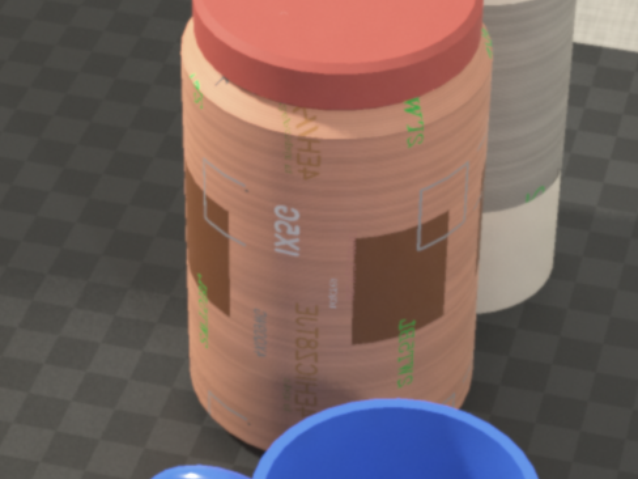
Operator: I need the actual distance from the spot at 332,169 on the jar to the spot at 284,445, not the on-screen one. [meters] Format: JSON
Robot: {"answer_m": 0.083}
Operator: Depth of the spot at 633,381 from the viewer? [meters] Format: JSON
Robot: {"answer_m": 0.743}
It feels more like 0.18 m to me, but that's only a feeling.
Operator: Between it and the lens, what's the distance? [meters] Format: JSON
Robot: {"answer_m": 0.743}
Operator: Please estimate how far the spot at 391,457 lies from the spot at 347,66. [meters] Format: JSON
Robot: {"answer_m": 0.1}
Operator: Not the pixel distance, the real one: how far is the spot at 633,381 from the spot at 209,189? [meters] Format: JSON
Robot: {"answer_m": 0.157}
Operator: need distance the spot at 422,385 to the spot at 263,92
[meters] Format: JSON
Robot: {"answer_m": 0.111}
